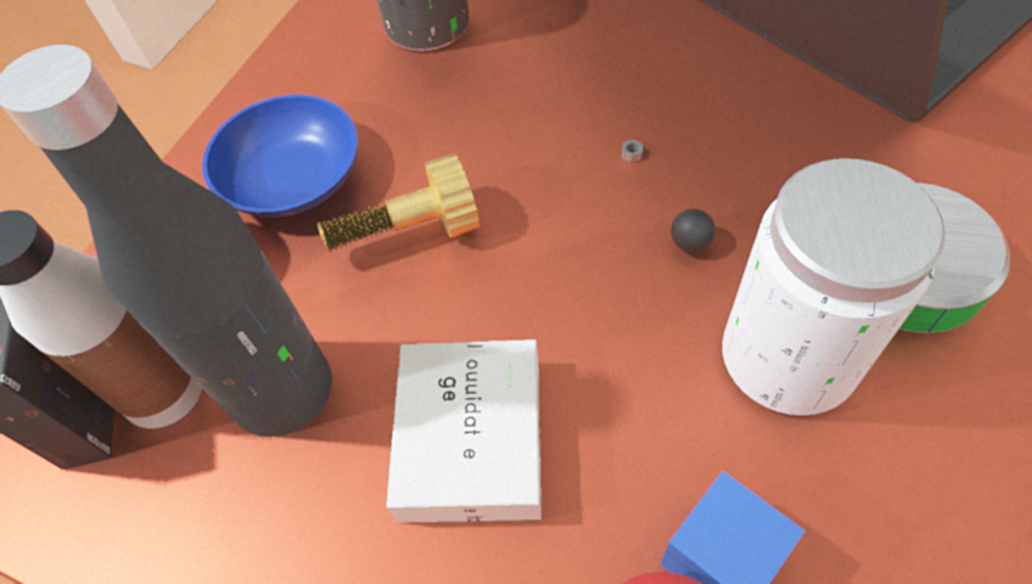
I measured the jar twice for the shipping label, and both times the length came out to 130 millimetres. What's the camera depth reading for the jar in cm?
29.8

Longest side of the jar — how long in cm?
13

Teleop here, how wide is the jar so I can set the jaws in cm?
6.8

